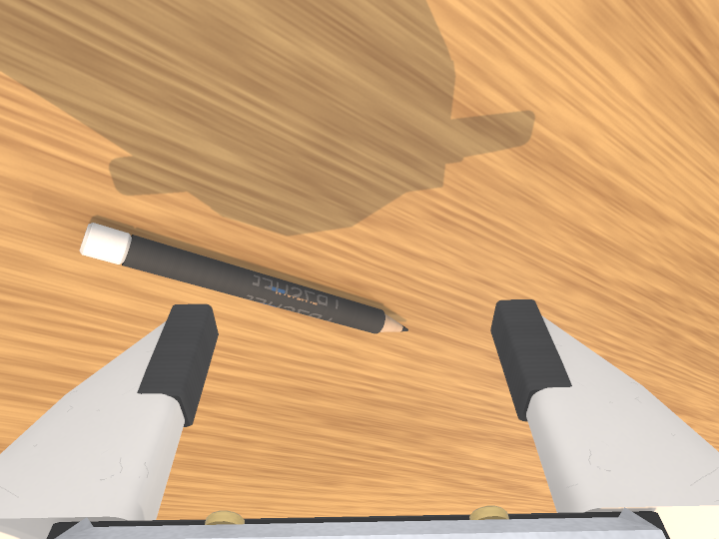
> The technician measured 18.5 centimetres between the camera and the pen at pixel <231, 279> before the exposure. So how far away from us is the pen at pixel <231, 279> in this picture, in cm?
18.5
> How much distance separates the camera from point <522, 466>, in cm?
35.9
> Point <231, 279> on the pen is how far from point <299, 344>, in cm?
5.7
